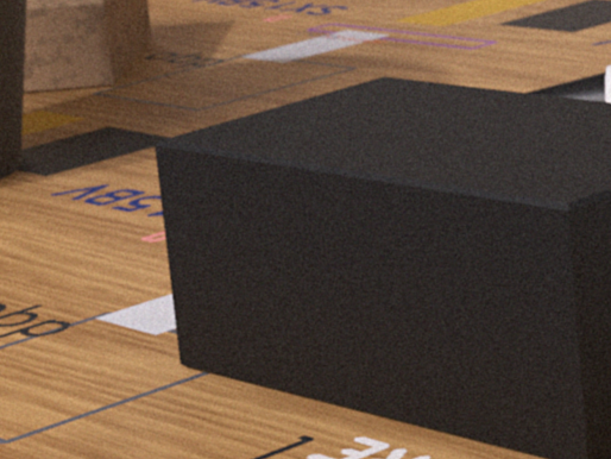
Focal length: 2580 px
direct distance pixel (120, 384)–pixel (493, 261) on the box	3.3 in
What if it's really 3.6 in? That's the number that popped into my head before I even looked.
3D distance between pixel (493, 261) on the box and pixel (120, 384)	3.3 in
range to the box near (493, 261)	14.3 in
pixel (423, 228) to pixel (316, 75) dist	11.1 in
